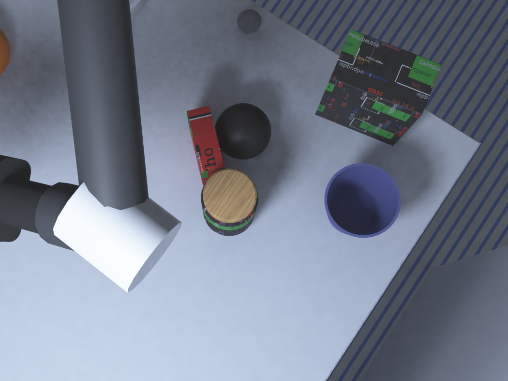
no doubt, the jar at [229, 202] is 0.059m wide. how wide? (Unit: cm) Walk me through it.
Actual size ≈ 5.9 cm (from the question)
So the width is 5.9 cm.
